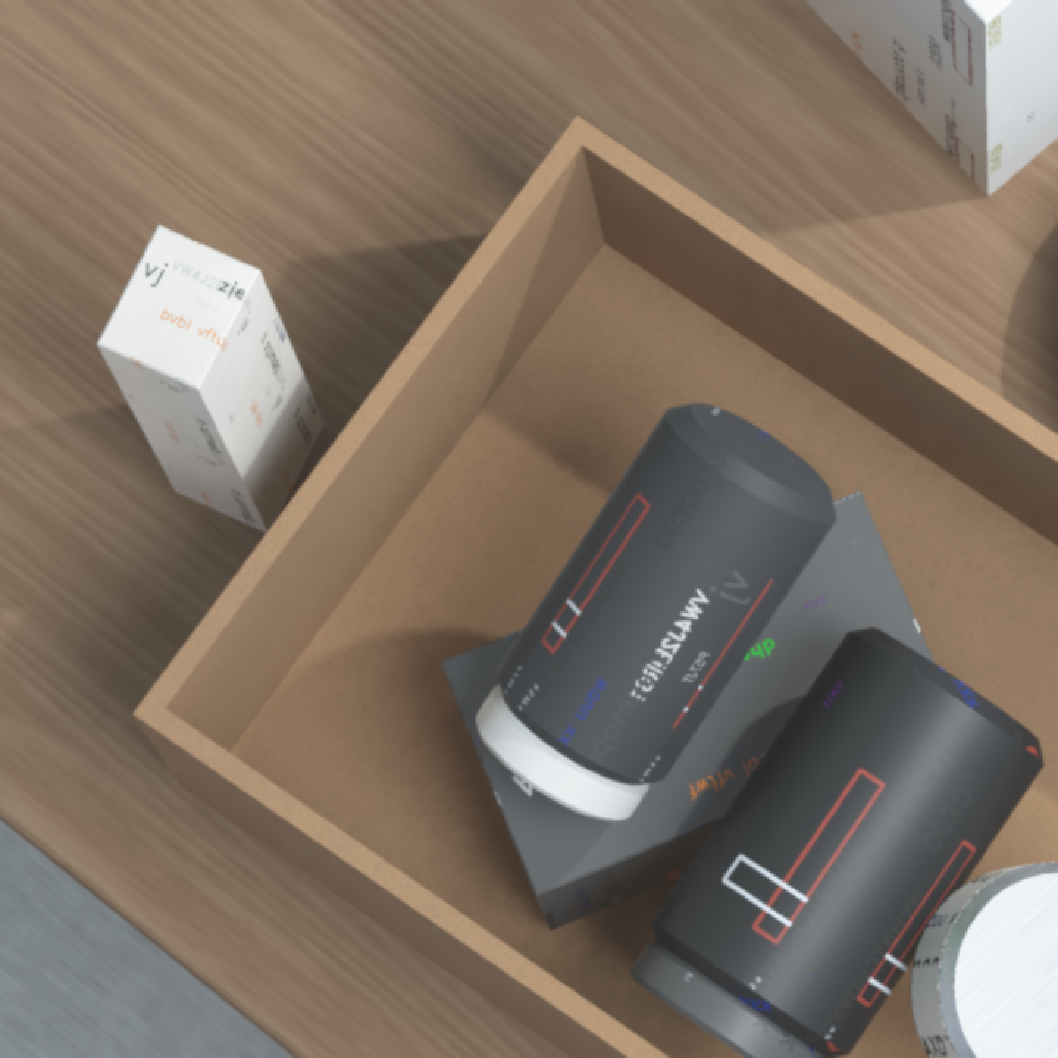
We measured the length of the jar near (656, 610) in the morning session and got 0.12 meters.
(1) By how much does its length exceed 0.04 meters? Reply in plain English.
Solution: That comes to 0.08 meters.
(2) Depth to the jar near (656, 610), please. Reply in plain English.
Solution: Depth: 1.7 meters.
